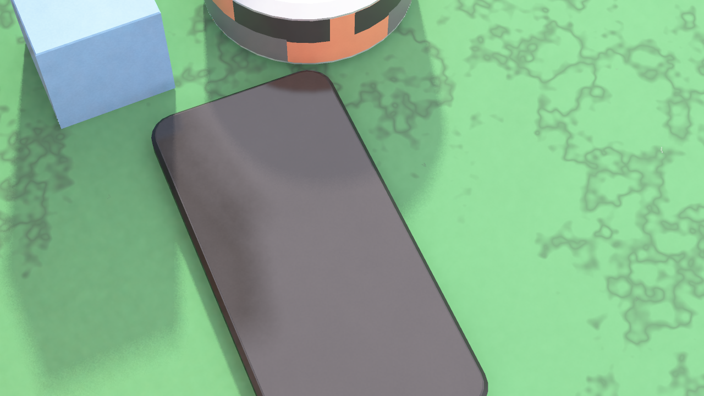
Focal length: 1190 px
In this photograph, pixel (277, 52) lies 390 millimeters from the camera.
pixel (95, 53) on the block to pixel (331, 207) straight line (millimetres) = 86
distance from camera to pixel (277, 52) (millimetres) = 390
